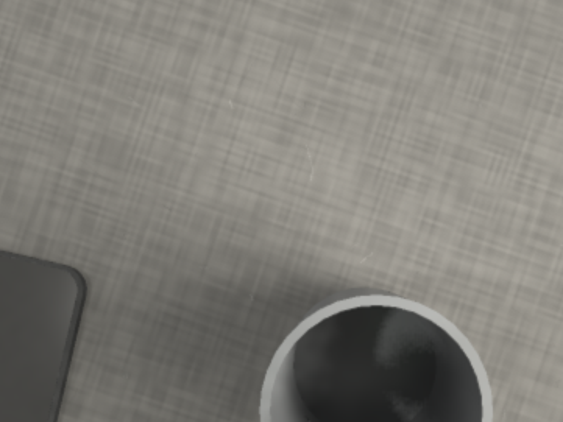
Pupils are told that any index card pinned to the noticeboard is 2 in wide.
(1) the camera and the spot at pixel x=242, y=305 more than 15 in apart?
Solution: no
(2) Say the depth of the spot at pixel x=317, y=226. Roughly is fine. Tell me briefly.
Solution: It's about 13 in away.
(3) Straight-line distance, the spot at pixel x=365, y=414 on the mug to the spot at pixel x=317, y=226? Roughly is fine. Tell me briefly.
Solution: approx 3 in
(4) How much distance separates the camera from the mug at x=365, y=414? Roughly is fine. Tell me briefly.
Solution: Around 12 in.
